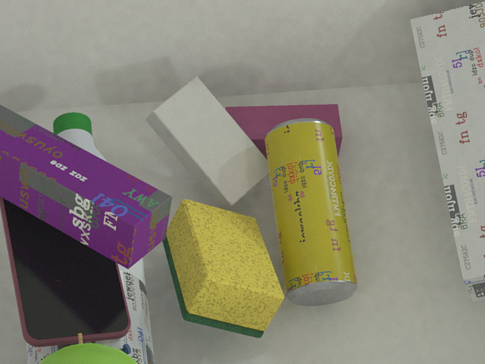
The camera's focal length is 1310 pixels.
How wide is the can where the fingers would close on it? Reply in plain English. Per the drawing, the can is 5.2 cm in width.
The span of the can from edge to edge is 5.2 cm.

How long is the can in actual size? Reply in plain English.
The true length of the can, not its pixel size, is 14.1 cm.

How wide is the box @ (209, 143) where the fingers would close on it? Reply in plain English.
Edge to edge, the box @ (209, 143) spans 5.3 cm.

